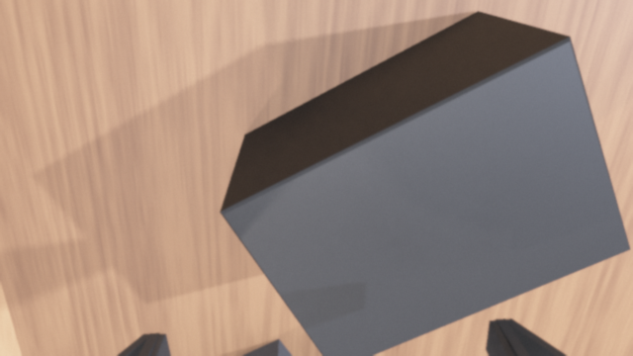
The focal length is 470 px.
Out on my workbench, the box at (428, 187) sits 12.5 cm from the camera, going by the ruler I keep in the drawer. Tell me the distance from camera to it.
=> 12.5 cm
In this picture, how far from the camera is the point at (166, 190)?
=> 19.4 cm
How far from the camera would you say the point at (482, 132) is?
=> 11.9 cm
